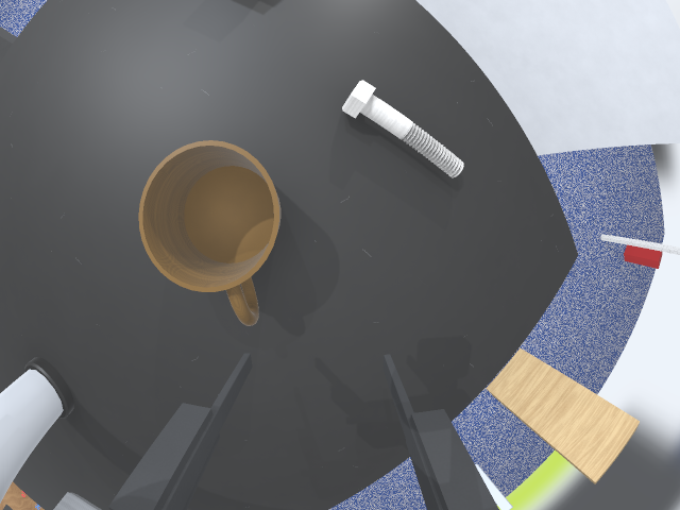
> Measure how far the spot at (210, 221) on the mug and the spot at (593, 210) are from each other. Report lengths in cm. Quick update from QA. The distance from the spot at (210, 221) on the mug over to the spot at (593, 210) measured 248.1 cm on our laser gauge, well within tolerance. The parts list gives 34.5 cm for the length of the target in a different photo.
248.1 cm
